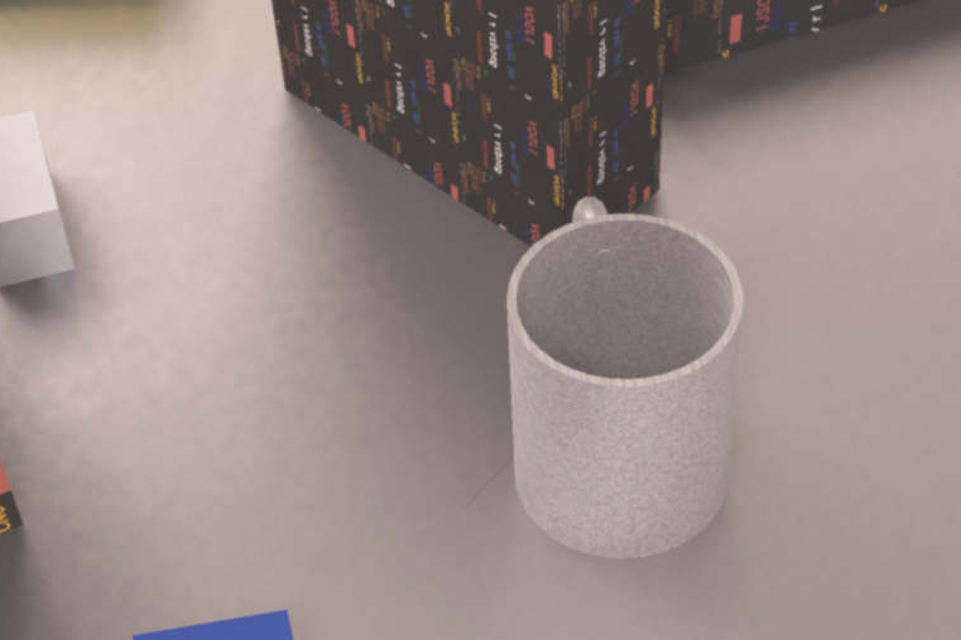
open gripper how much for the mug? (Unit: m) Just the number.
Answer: 0.074
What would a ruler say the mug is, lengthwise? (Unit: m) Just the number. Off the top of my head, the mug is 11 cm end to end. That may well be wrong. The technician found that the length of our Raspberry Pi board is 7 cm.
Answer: 0.119
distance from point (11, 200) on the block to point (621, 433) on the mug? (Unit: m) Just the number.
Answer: 0.278
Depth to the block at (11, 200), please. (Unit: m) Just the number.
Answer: 0.806
